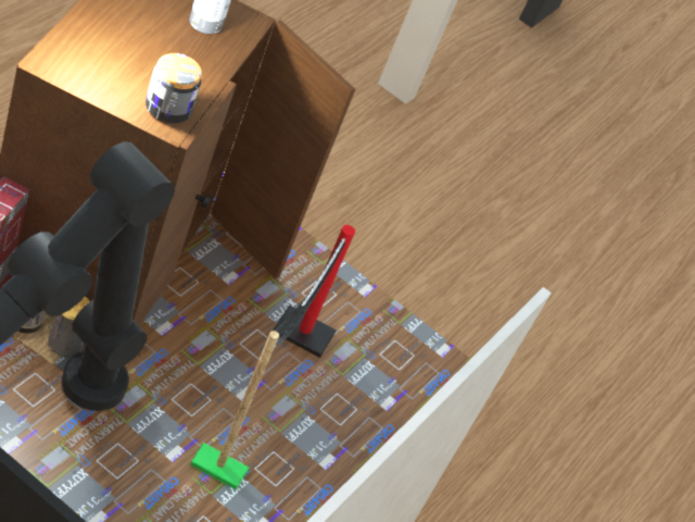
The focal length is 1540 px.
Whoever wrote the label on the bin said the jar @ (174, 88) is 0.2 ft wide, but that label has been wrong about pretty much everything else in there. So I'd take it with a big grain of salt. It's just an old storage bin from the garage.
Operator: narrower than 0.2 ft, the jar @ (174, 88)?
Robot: No
